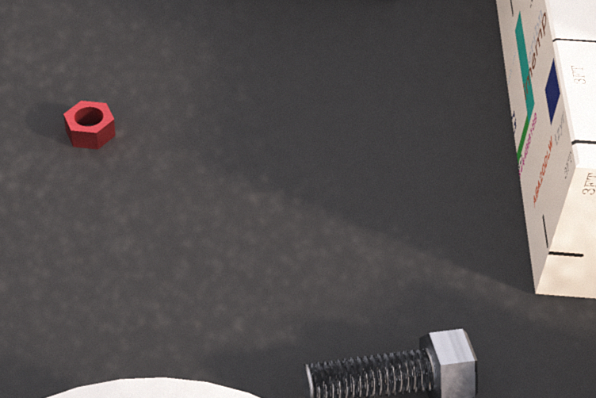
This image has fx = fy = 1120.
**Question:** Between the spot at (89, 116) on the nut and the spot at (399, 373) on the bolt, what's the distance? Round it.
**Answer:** 12 cm

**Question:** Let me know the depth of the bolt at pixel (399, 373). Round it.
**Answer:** 26 cm

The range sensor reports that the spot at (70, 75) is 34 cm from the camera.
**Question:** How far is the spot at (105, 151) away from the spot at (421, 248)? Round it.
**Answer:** 9 cm

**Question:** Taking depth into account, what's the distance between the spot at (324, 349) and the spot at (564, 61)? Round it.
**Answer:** 9 cm

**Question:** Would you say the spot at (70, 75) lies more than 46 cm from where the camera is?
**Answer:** no

